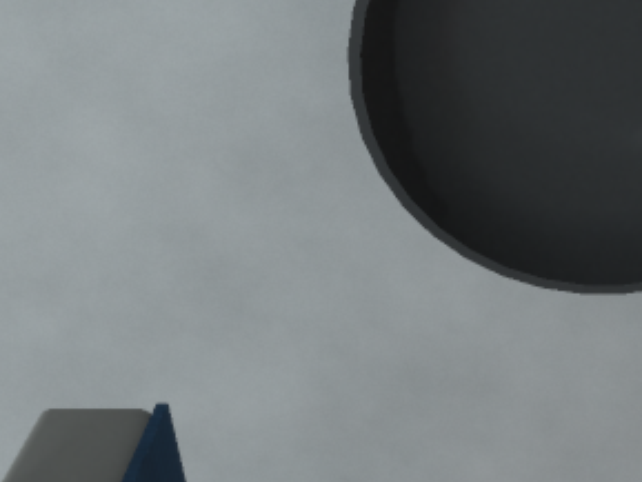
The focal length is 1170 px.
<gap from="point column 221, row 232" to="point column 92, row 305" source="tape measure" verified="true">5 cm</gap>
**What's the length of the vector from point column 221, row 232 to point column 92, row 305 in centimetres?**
5 cm

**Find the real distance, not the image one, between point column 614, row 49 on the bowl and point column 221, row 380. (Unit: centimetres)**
~16.8 cm

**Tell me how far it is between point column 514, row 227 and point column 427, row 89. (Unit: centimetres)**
~4.4 cm

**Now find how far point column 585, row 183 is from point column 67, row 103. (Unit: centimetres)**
~14.5 cm

